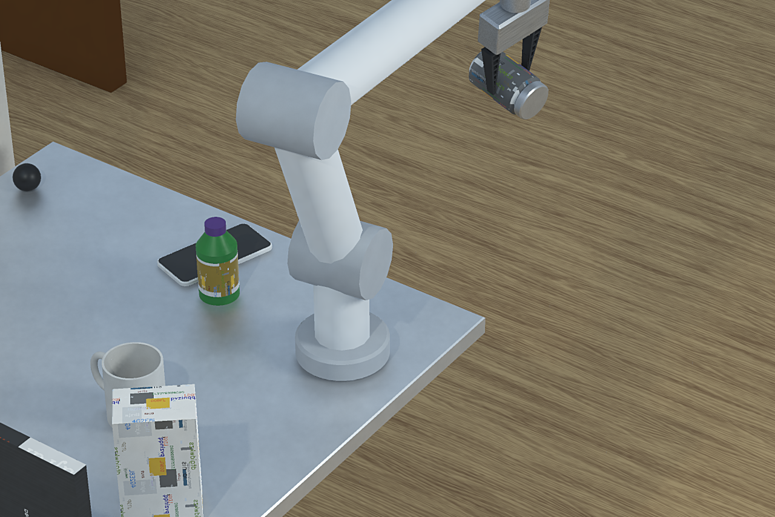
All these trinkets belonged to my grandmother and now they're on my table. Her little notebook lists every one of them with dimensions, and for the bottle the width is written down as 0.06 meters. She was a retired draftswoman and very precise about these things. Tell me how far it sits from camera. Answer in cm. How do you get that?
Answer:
Actual size = 6.0 cm (given)
Endpoints: (197, 262), (237, 259)
Apparent size = sqrt((237 - 197)^2 + (262 - 259)^2) = 40 px
Focal length: about 2300 px
Depth = focal length * actual size / apparent size = 2300 * 6.0 / 40 = 345.0 cm
